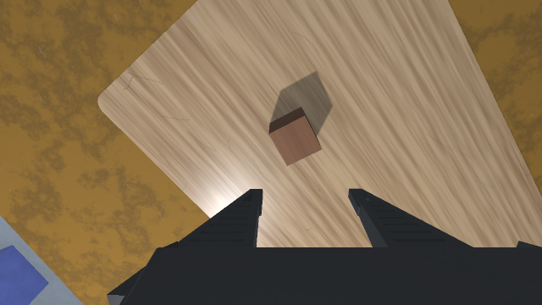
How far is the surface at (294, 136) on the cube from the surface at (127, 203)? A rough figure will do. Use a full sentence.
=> Measured point to point, the surface at (294, 136) on the cube and the surface at (127, 203) are 16 cm apart.
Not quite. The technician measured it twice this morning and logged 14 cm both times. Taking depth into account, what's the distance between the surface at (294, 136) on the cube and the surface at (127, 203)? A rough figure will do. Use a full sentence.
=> Going straight from the surface at (294, 136) on the cube to the surface at (127, 203) covers 14 cm.
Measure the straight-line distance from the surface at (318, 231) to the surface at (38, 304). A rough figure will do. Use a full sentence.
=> Going straight from the surface at (318, 231) to the surface at (38, 304) covers 181 cm.
